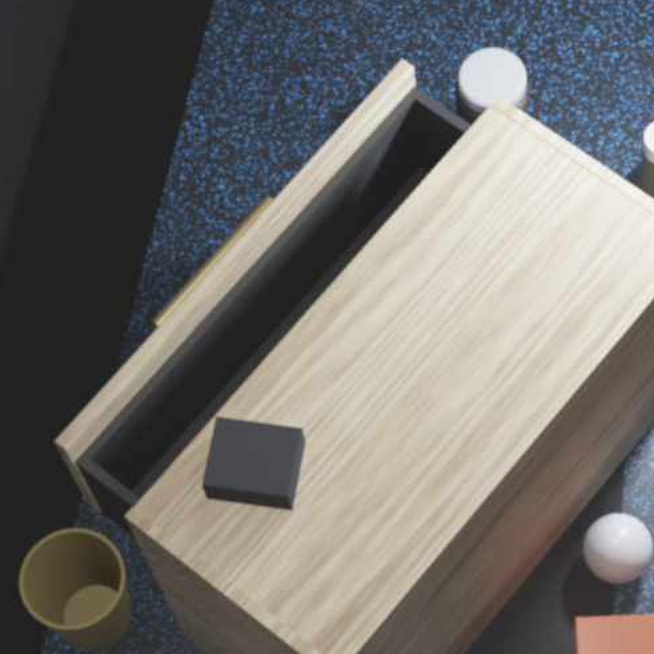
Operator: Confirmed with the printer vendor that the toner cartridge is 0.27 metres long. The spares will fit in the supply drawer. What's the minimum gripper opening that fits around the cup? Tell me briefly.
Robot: About 0.1 metres.
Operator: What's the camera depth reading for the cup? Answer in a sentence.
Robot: That's 1.79 metres.
